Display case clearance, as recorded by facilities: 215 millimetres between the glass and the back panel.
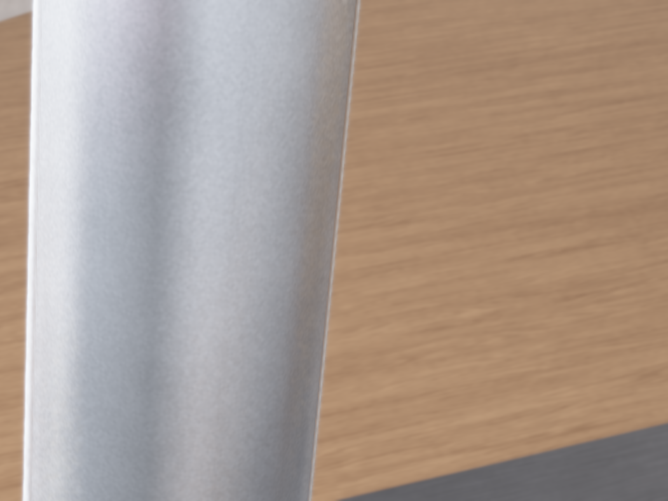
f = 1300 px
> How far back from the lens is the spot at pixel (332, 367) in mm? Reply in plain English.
The camera is separated from the spot at pixel (332, 367) by 2083 millimetres.
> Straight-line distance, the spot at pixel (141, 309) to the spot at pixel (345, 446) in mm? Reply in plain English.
The distance from the spot at pixel (141, 309) to the spot at pixel (345, 446) is 1730 millimetres.
